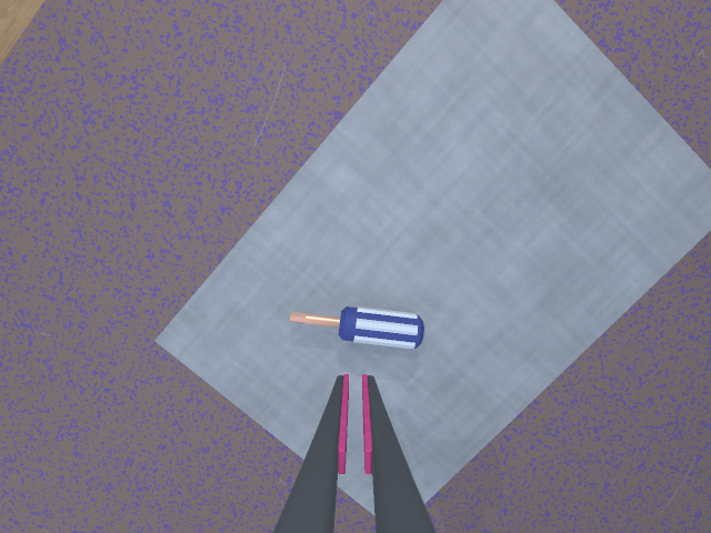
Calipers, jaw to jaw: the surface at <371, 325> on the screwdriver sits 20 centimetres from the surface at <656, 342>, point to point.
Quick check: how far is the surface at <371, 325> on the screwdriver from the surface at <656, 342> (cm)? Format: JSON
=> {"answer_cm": 20}
